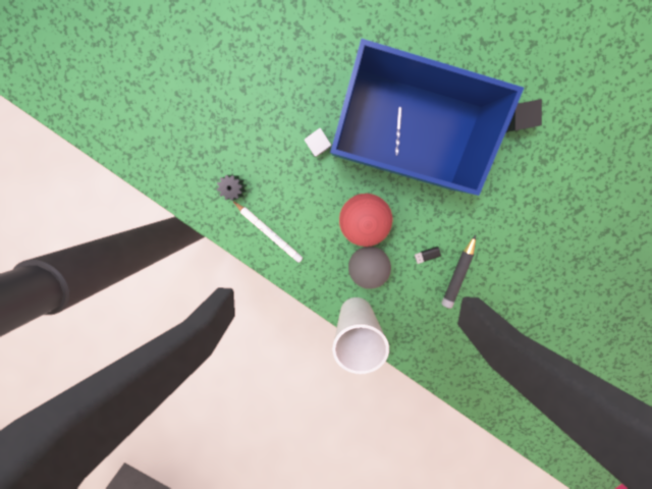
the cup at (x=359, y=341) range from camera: 39.9 cm
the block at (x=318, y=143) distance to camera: 35.1 cm
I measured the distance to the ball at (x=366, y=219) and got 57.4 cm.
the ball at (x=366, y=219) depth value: 57.4 cm
